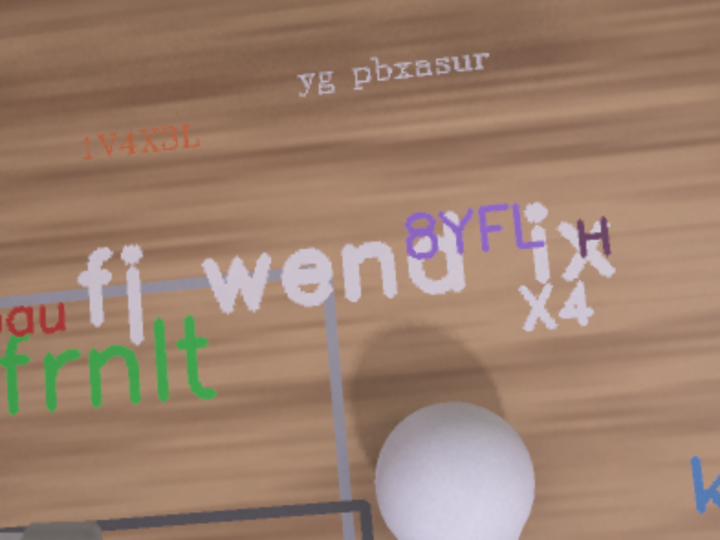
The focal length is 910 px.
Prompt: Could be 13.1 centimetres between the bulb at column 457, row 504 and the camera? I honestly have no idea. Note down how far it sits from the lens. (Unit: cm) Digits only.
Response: 18.2

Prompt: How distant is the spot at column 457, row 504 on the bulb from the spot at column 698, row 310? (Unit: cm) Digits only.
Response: 7.9

